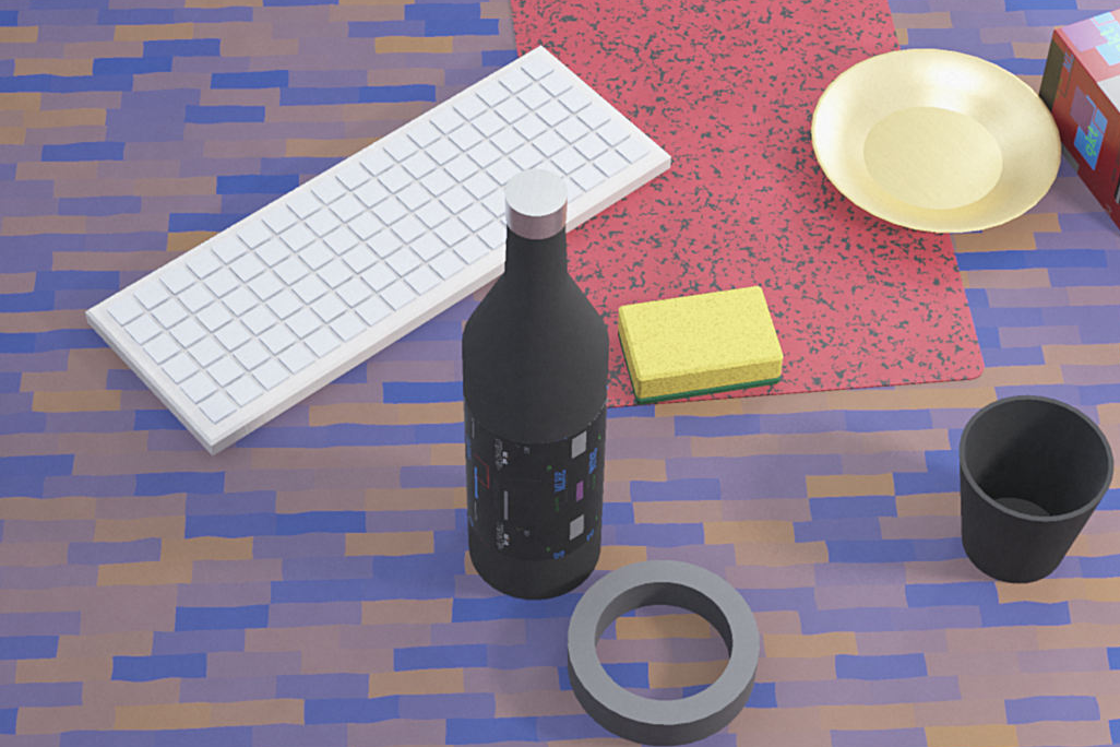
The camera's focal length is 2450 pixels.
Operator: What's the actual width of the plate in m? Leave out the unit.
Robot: 0.16
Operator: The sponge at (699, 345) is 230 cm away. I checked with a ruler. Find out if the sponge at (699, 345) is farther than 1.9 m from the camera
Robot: Yep.
